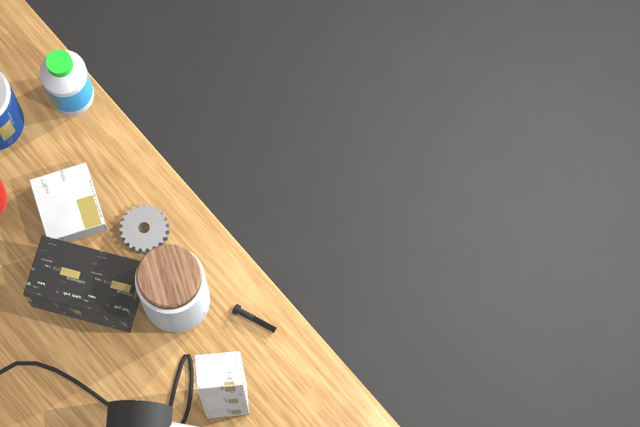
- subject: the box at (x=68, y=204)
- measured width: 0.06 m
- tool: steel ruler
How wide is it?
0.06 m
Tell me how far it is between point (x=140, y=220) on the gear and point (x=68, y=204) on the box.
approx. 0.07 m
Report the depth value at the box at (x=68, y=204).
approx. 1.82 m
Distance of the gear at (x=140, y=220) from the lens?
approx. 1.82 m
